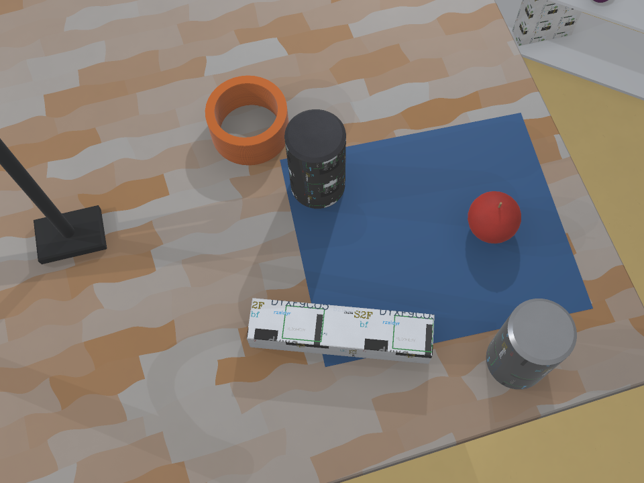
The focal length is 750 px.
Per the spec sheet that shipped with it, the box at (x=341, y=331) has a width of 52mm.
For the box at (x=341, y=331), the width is 52mm.
